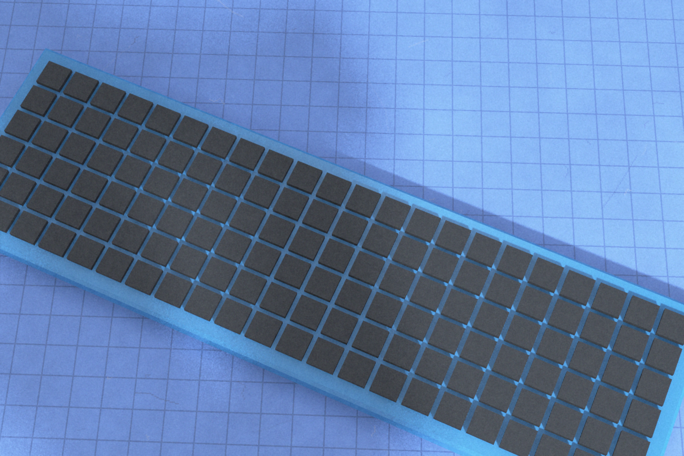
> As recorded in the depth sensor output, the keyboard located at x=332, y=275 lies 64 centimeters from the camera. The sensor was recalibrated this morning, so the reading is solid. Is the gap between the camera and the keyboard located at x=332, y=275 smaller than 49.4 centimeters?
nope
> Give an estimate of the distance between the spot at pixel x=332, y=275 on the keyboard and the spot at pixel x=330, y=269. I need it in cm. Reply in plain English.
Measured point to point, the spot at pixel x=332, y=275 on the keyboard and the spot at pixel x=330, y=269 are 0.6 centimeters apart.
